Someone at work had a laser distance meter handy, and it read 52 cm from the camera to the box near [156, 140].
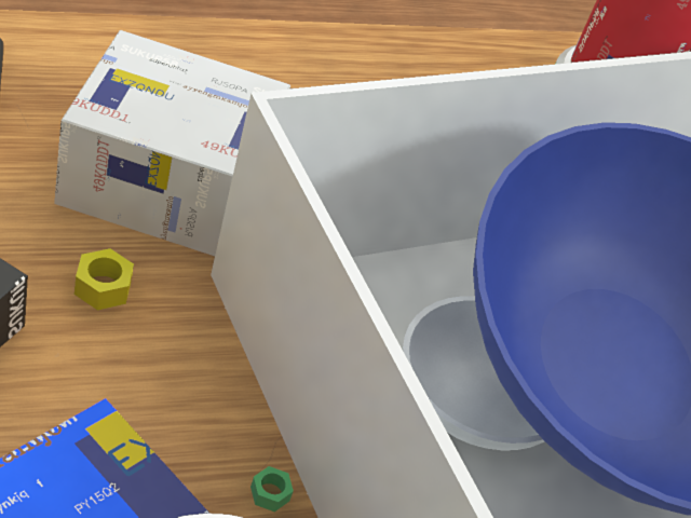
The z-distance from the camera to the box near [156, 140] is 52 cm.
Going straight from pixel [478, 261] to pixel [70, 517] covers 17.5 cm.
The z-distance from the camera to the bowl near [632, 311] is 53.5 cm.
